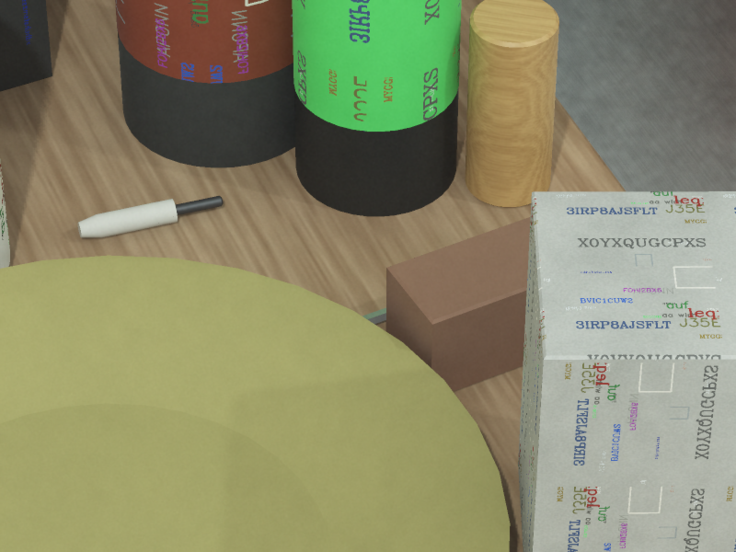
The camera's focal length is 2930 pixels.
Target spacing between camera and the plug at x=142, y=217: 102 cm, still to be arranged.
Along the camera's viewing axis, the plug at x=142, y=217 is 106 cm out.
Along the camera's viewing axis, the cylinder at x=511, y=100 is 104 cm out.
